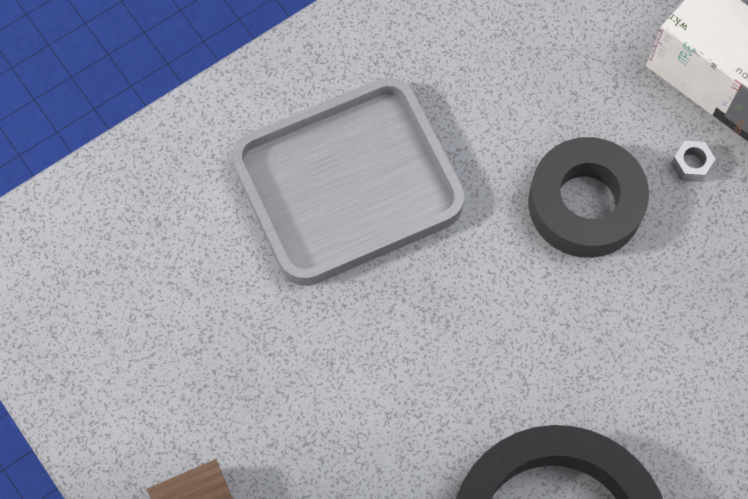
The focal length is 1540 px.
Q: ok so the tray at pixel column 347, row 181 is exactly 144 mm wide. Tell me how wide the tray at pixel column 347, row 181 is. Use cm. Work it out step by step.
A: Actual span: about 14.4 cm (from the question)
No estimate is needed, so the answer is 14.4 cm.
